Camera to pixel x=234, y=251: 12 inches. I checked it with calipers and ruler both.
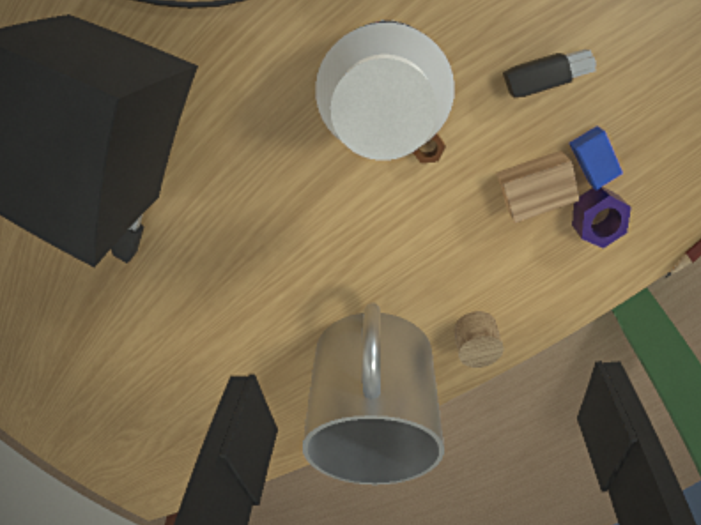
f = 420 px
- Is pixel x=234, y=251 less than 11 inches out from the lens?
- No.
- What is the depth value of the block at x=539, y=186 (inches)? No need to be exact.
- Approx. 9 inches.
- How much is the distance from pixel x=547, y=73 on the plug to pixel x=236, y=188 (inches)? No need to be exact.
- Approx. 8 inches.
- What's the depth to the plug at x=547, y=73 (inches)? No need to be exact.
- Approx. 8 inches.
